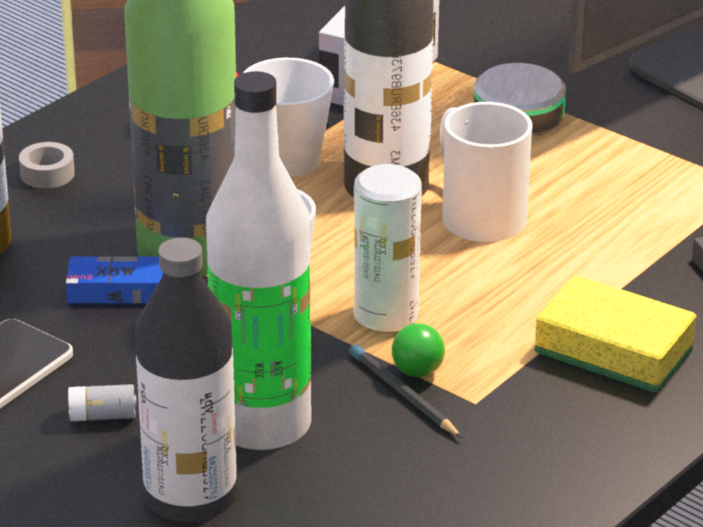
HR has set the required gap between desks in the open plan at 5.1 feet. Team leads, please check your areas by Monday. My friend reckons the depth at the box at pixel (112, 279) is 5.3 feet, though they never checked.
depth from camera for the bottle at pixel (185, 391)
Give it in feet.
5.6
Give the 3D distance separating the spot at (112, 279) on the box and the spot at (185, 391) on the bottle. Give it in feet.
1
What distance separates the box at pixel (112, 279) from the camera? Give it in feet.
6.6
